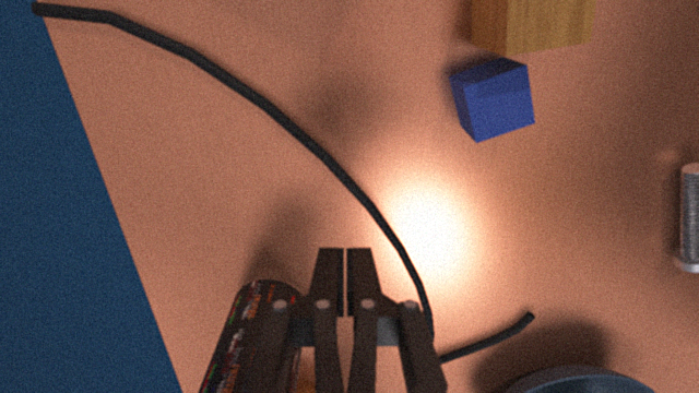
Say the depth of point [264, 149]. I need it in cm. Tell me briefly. About 21 cm.
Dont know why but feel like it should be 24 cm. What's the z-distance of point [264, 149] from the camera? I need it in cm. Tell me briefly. Depth: 21 cm.
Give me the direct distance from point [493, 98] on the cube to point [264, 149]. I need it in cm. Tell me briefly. ~12.5 cm
